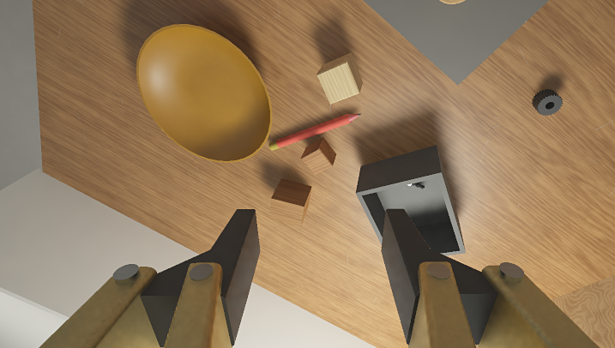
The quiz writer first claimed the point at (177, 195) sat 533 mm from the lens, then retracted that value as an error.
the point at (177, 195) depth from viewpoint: 600 mm
